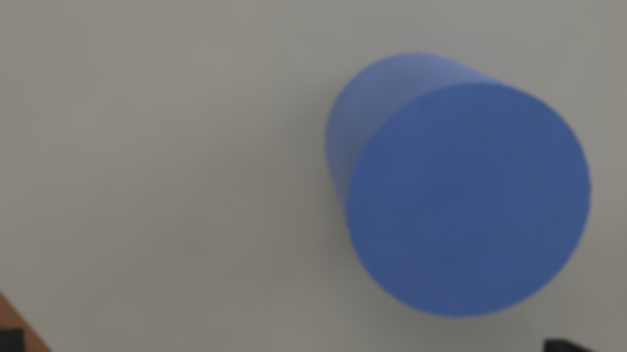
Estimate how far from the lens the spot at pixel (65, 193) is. 8 inches.
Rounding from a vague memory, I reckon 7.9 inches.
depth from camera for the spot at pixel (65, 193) 8 inches.
